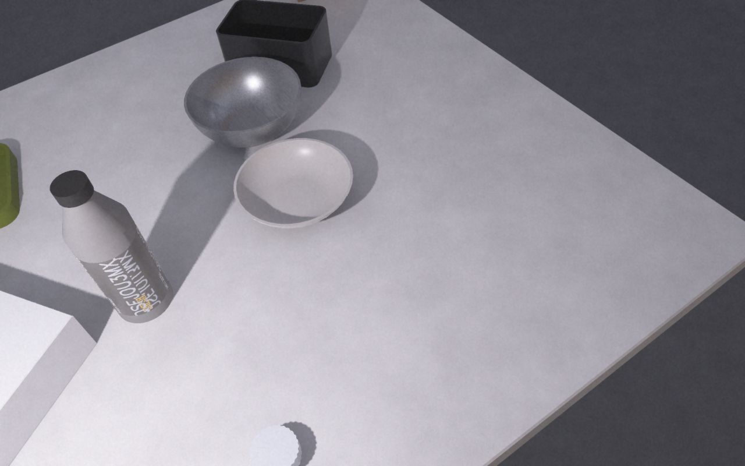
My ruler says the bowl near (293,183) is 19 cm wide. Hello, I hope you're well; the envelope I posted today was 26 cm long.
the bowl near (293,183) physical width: 19 cm
